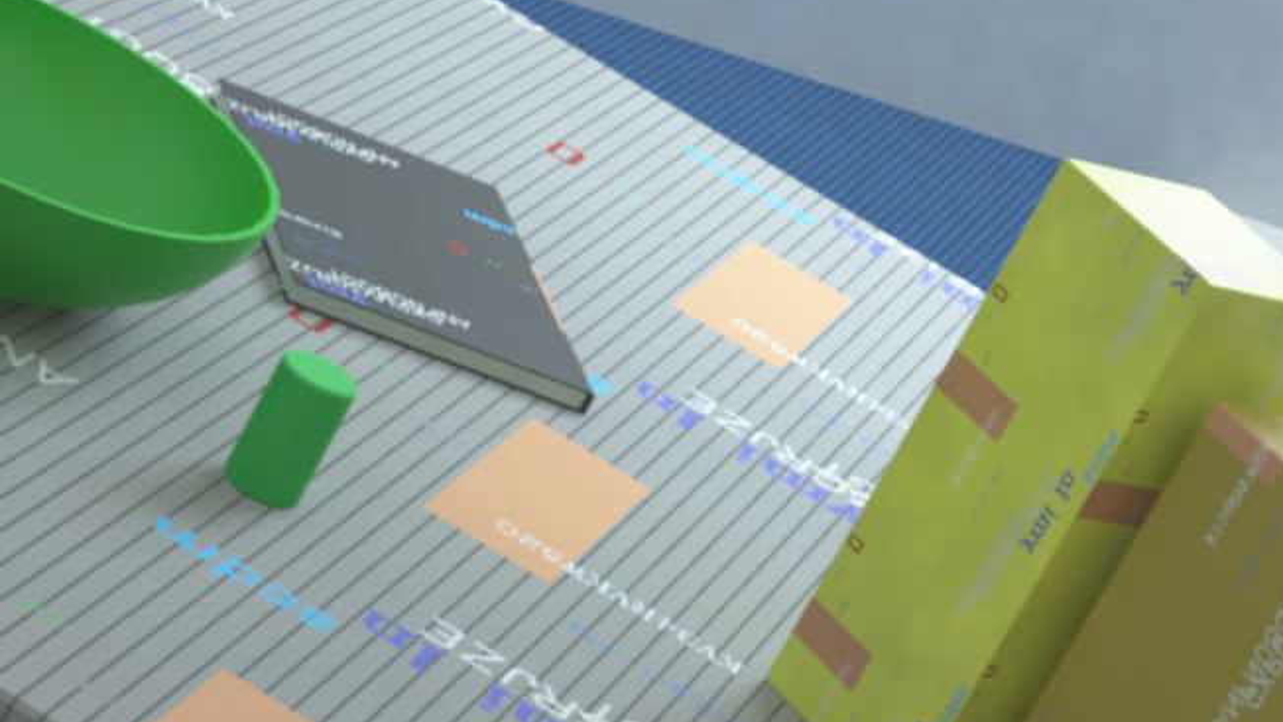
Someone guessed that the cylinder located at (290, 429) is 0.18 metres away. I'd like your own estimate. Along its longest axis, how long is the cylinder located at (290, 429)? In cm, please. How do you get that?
Depth ≈ 160.6 cm
Opposite edges: (253, 497), (327, 360)
Size in pixels = √((327 - 253)² + (497 - 360)²) = 156 px
Focal length ≈ 5140 px
Physical size = depth × size in pixels / focal length = 160.6 × 156 / 5140 = 4.9 cm
